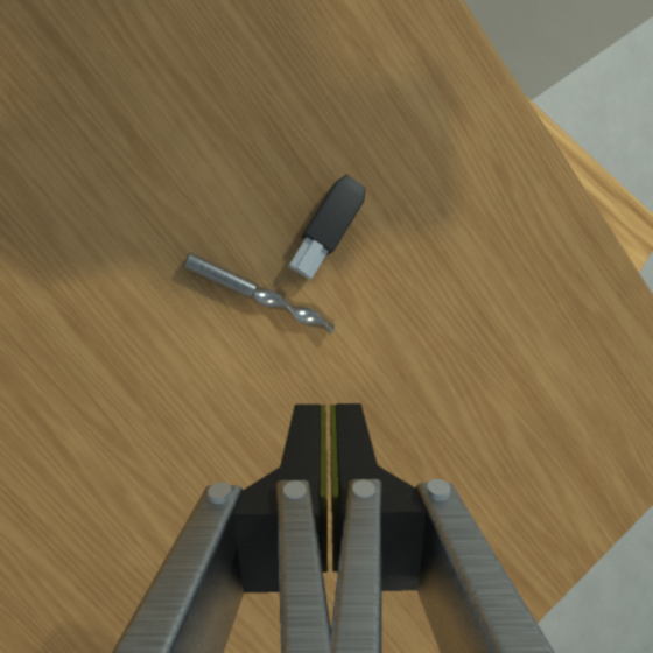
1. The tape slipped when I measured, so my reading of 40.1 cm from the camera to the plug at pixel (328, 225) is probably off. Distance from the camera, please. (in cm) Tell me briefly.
Roughly 22 cm from the viewpoint.
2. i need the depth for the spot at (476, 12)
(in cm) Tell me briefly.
I'd estimate 65.8 cm.
